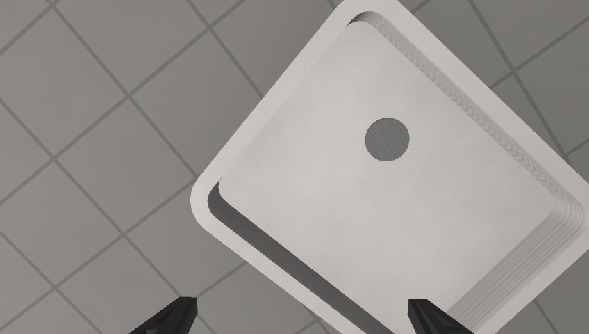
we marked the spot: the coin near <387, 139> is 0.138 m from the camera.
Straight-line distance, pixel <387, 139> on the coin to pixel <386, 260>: 0.051 m.
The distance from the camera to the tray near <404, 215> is 0.146 m.
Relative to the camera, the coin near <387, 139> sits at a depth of 0.138 m.
